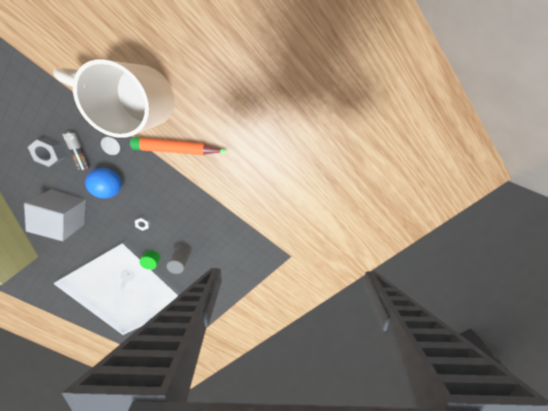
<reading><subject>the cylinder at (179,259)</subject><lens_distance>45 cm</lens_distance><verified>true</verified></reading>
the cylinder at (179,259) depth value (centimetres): 45
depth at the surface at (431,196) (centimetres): 46
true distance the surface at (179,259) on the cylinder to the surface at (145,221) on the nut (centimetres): 10
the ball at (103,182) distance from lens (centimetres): 38
